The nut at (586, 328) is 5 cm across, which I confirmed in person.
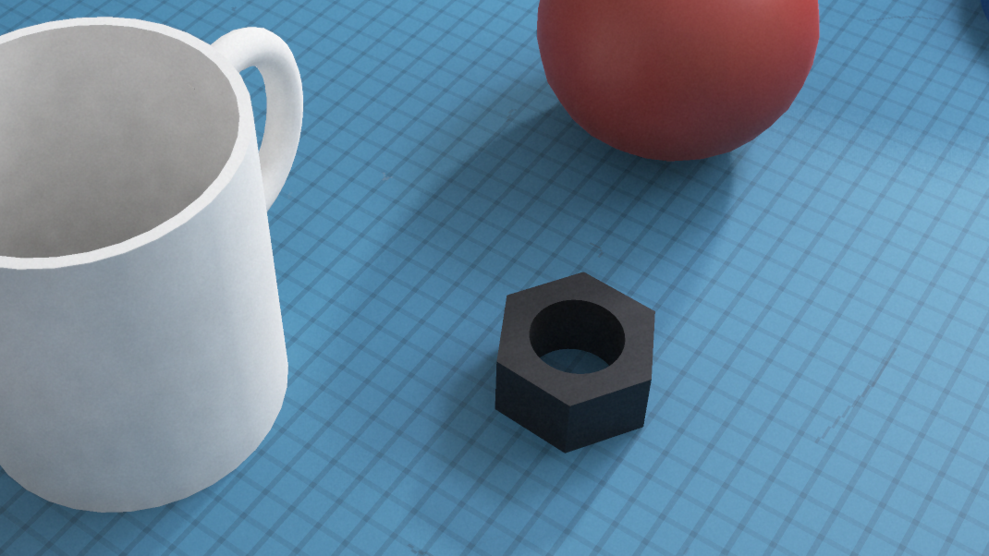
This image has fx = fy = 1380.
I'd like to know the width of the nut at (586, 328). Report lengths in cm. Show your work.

Real size: about 5.0 cm (from the question)
So the width is 5.0 cm.
